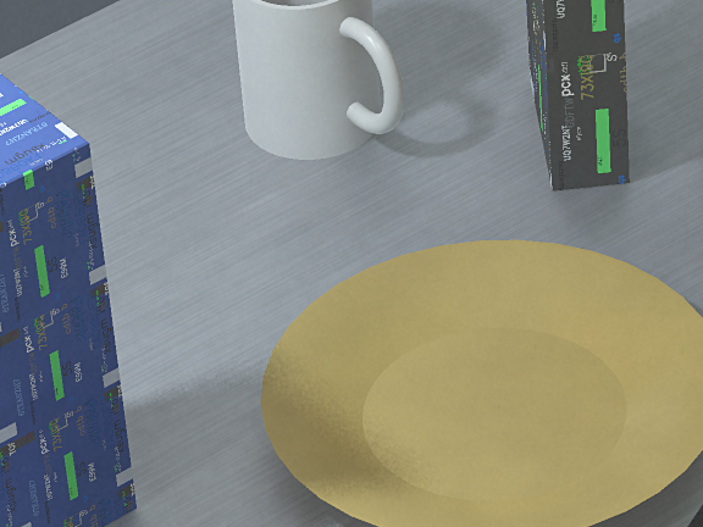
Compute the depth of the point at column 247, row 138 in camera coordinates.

218 centimetres

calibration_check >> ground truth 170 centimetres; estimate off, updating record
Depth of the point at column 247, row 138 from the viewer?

170 centimetres

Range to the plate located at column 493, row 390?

157 centimetres

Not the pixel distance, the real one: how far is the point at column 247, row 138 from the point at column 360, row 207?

6 centimetres

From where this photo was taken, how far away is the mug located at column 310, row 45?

165 centimetres

